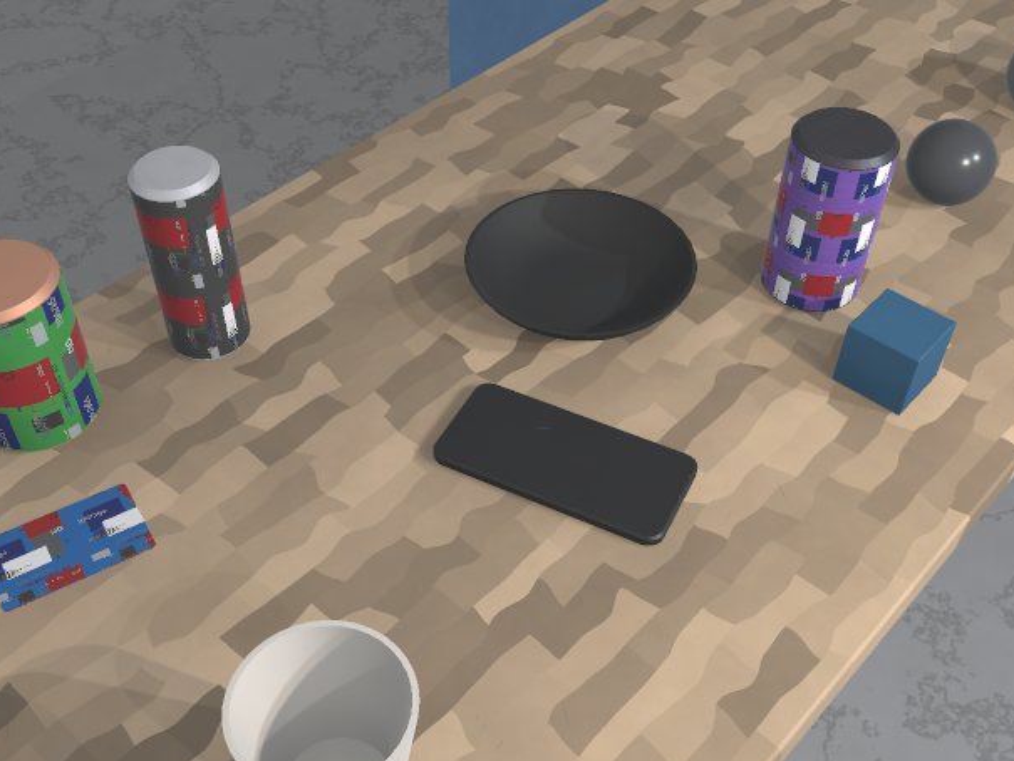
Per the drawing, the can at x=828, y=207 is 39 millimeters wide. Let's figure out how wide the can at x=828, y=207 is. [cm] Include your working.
Real size ≈ 3.9 cm, as given
There's nothing to calculate: the width is 3.9 cm.
